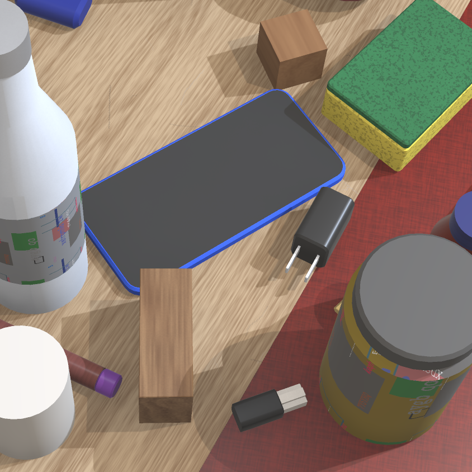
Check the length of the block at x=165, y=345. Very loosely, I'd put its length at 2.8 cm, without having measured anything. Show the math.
Depth ~ 68.1 cm
Opposite edges: (166, 268), (166, 422)
Size in the image = 422 - 268 = 154 px
Focal length ~ 1230 px
Actual size = depth * size in the image / focal length = 68.1 * 154 / 1230 = 8.5 cm
